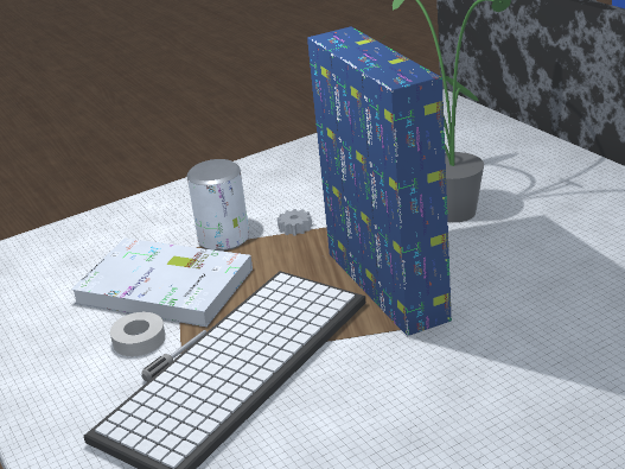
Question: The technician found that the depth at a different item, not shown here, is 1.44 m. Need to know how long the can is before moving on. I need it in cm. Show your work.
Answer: Distance from the camera ≈ 136.4 cm
Edges: (211, 161), (226, 250)
Size in pixels = √((226 − 211)² + (250 − 161)²) = 90 px
Focal length ≈ 990 px
Physical size = distance from the camera × size in pixels ÷ focal length = 136.4 × 90 ÷ 990 = 12.4 cm
